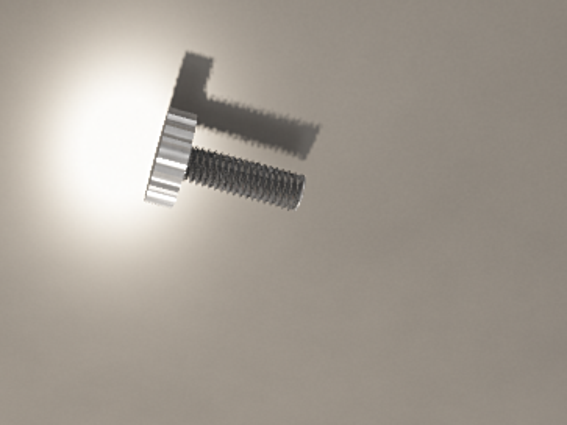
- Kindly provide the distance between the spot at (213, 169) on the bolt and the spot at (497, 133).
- Close to 7.3 centimetres.
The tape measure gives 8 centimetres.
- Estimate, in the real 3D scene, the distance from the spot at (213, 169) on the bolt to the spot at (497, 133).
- It comes to 8 centimetres.
